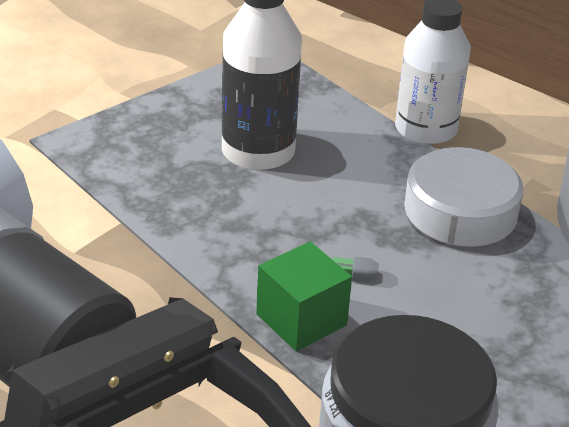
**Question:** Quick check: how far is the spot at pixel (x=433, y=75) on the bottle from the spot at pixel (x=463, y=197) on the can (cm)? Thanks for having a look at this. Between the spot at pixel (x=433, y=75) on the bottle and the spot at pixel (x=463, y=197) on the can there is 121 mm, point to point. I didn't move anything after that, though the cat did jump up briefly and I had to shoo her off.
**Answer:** Based on your figure, 12.1cm.

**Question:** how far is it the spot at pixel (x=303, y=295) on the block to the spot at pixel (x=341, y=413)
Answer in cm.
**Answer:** 19.3cm

